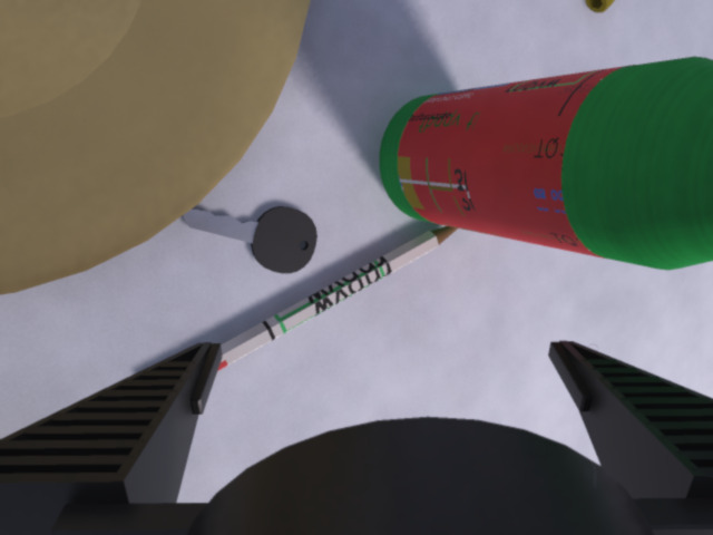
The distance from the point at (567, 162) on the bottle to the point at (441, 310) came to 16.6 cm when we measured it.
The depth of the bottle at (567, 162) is 18.7 cm.
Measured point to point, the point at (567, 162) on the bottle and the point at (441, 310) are 16.6 cm apart.
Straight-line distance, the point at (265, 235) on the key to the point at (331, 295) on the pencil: 4.7 cm.
